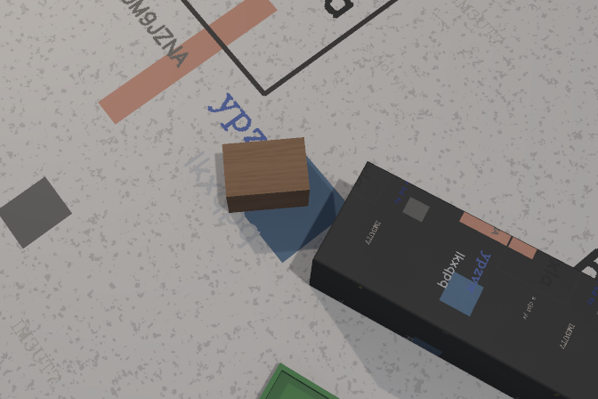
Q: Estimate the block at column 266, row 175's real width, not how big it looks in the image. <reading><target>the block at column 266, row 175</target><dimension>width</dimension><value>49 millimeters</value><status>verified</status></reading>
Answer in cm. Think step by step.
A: Physical span = 4.9 cm (given)
So the width is 4.9 cm.
